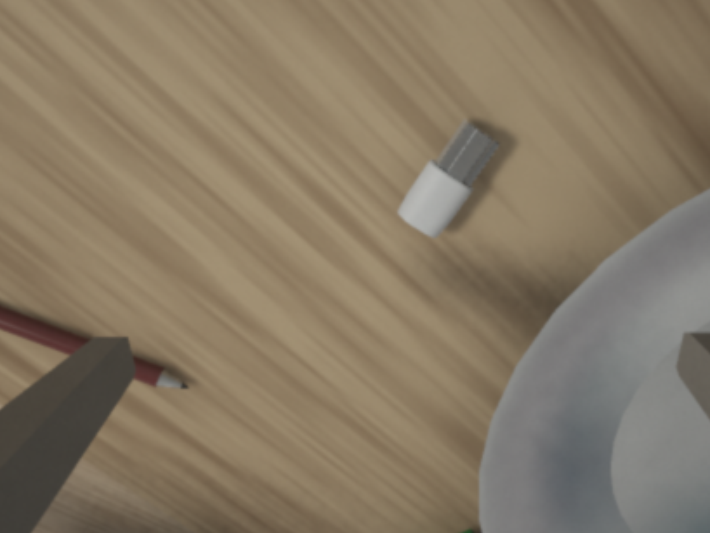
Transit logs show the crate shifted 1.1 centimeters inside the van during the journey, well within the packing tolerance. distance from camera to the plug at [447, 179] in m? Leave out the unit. 0.169
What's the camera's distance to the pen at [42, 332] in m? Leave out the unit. 0.203
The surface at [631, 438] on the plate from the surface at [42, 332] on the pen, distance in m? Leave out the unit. 0.212
